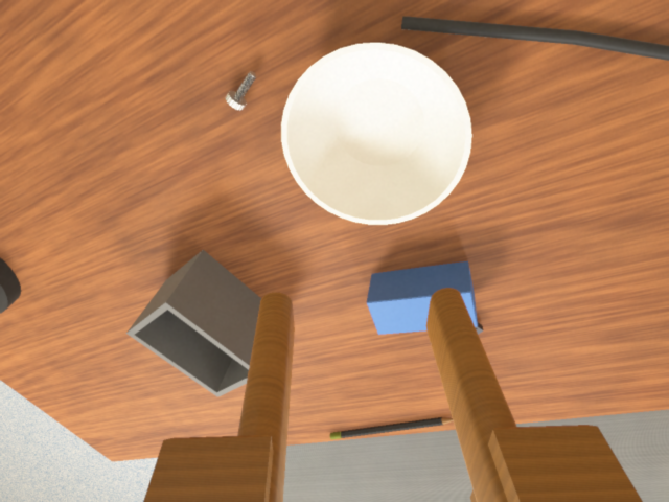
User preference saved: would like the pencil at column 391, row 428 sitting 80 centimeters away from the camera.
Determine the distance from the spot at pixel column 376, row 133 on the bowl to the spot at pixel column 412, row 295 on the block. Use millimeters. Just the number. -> 111
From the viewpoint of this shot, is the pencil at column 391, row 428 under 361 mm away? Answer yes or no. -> no
